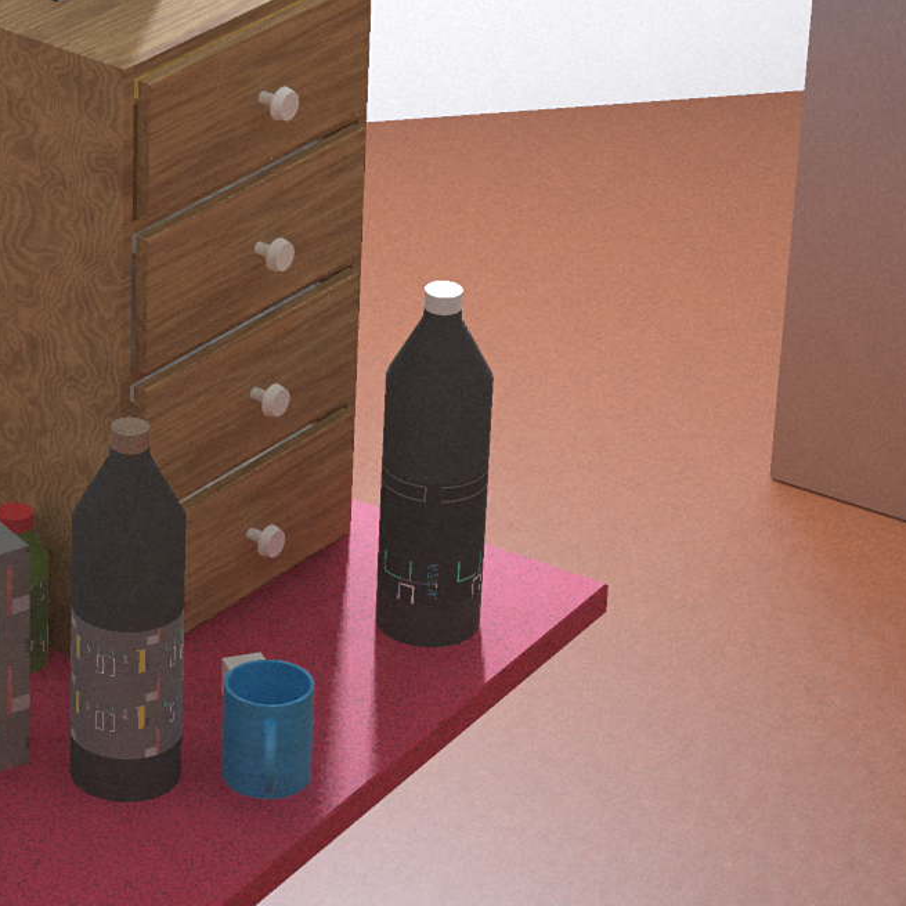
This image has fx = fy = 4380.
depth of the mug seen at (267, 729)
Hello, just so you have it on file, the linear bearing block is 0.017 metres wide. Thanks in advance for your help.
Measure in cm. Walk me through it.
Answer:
True span ≈ 6.9 cm
Opposite edges: (222, 728), (311, 730)
Span in the image = √((311 − 222)² + (730 − 728)²) = 89 px
Distance from the camera = focal length × true span ÷ span in the image = 4380 × 6.9 ÷ 89 = 339.6 cm
